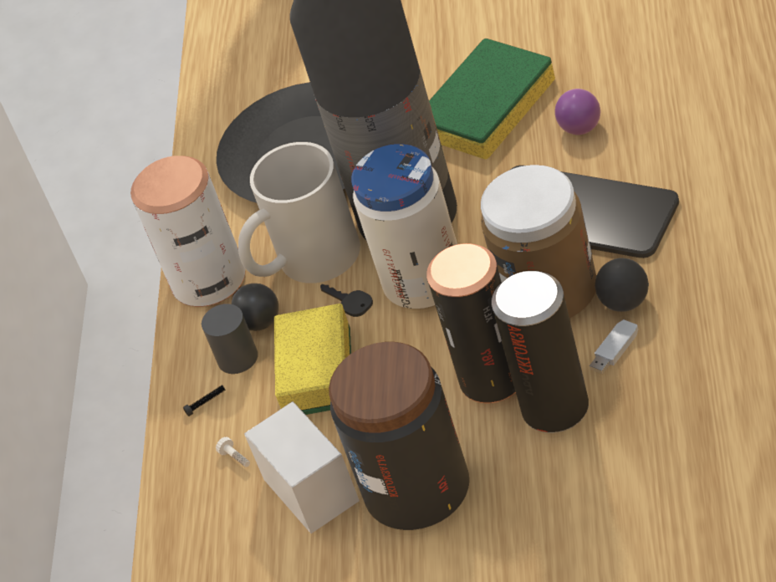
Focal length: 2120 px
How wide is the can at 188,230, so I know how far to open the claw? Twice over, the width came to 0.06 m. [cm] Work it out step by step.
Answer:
True span = 6.0 cm (given)
There's nothing to calculate: the width is 6.0 cm.
